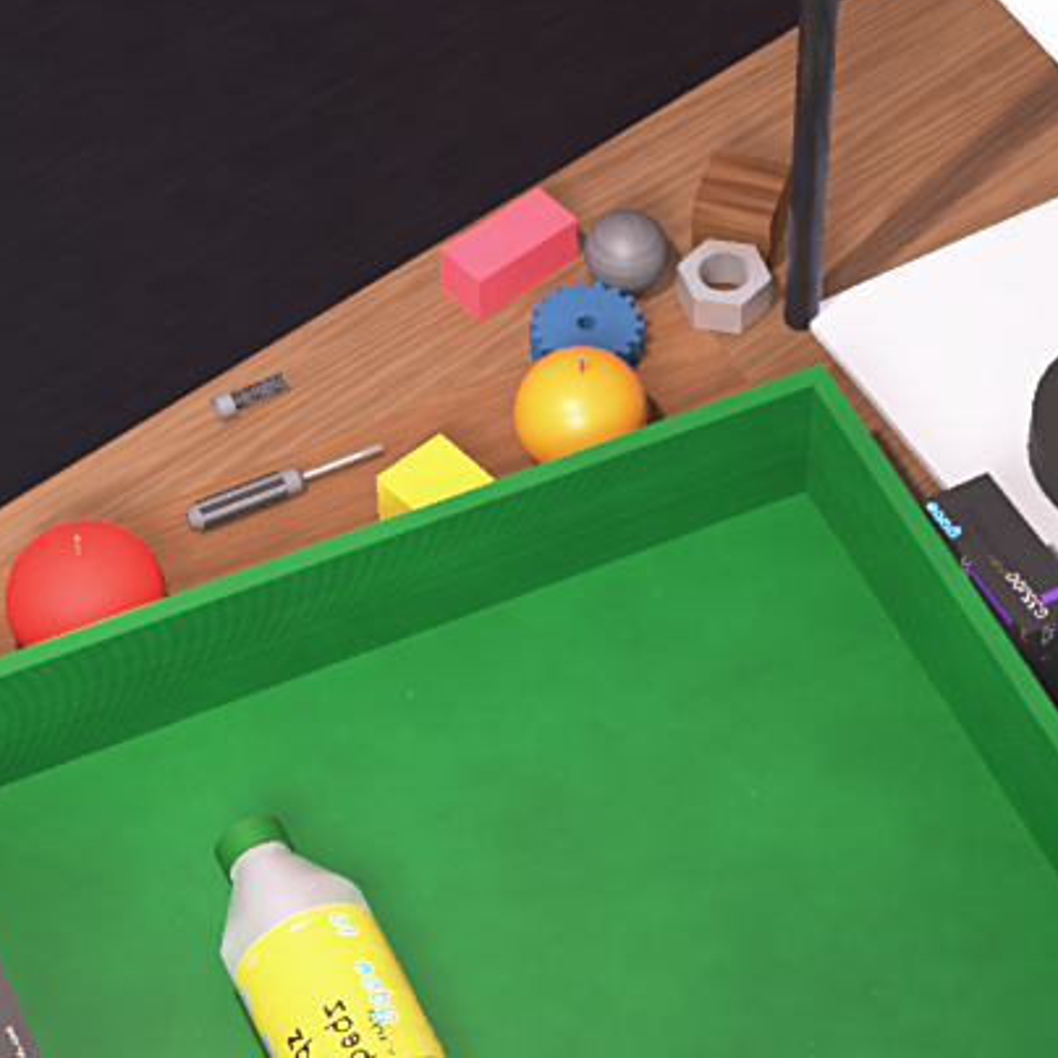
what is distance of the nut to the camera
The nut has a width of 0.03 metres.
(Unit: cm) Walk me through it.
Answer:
True size = 3.0 cm (as stated)
Edge pixels: (676, 280), (767, 292)
Size in the image = sqrt((767 - 676)^2 + (292 - 280)^2) = 92 px
Focal length ≈ 4070 px
Distance = focal length * true size / size in the image = 4070 * 3.0 / 92 = 132.7 cm
